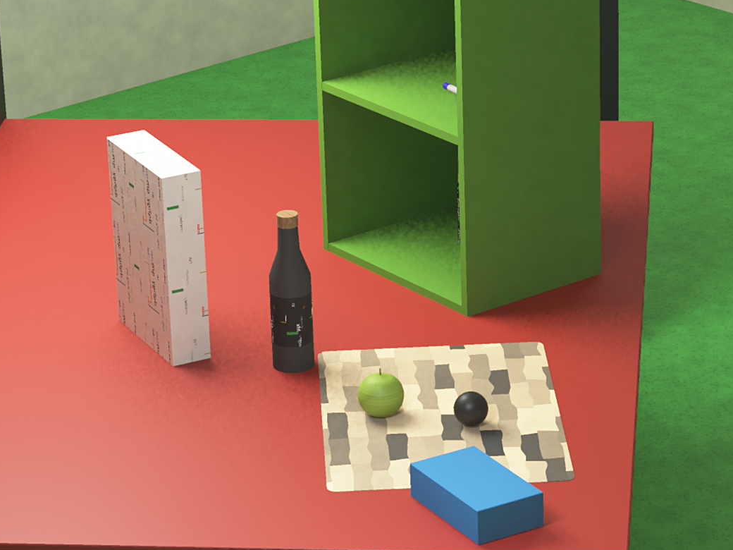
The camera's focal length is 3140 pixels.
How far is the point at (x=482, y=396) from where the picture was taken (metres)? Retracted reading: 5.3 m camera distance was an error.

around 4.3 m

